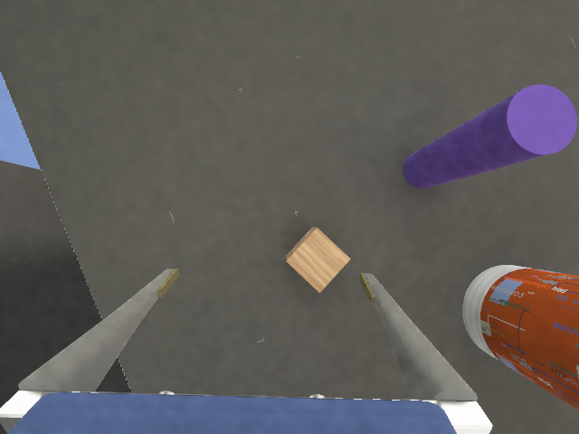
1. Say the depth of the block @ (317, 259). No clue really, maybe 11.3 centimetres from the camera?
13.7 centimetres
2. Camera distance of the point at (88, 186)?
16.4 centimetres
